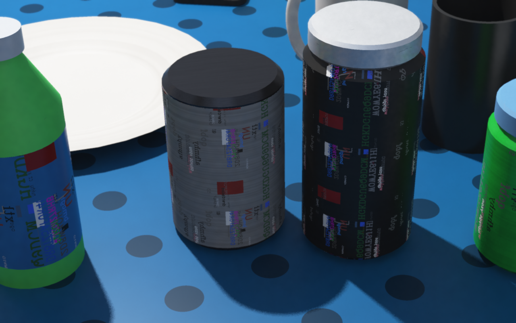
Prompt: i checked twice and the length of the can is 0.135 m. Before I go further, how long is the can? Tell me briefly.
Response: It's 0.135 m long.

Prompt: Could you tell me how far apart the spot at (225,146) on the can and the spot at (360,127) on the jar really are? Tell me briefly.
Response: I get 0.086 m.

